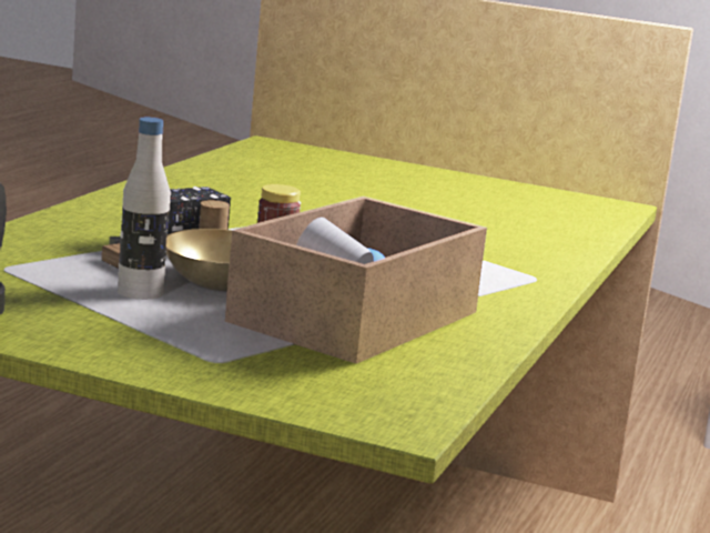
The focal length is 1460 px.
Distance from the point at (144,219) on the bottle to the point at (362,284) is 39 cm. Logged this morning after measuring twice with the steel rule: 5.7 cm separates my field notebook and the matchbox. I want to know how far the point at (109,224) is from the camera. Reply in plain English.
It's 270 cm away.

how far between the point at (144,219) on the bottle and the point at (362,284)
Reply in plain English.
It's 39 cm.

